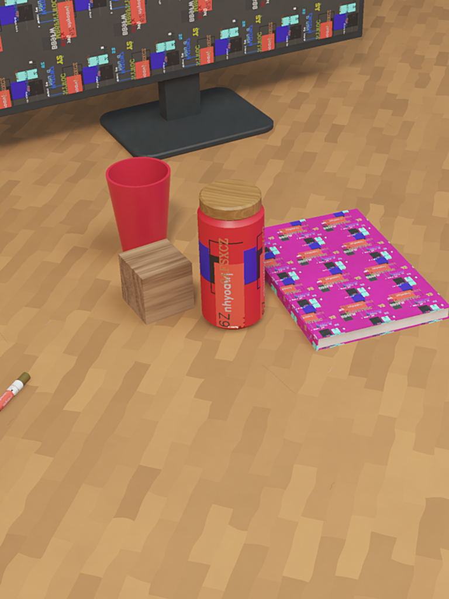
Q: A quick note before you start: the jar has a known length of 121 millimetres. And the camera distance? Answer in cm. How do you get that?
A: True span = 12.1 cm (as stated)
Opposite edges: (229, 179), (233, 329)
Apparent span = sqrt((233 - 229)**2 + (329 - 179)**2) = 150 px
Focal length ~ 980 px
Distance from the camera = focal length * true span / apparent span = 980 * 12.1 / 150 = 79.1 cm
